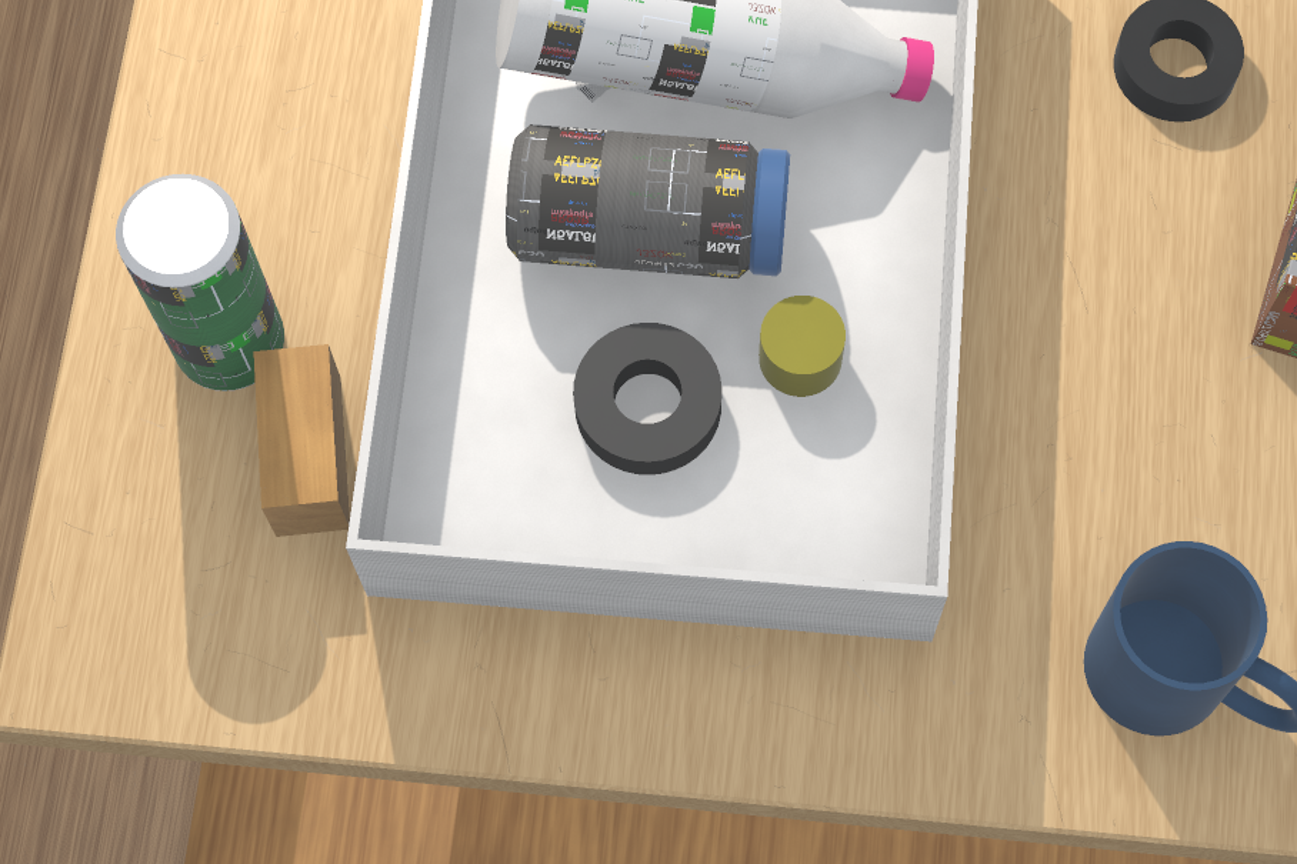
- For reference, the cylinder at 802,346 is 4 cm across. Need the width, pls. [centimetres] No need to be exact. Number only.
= 4
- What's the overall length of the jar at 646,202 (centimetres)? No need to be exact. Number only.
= 13
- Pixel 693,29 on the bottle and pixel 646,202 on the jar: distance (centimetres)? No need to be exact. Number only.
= 9
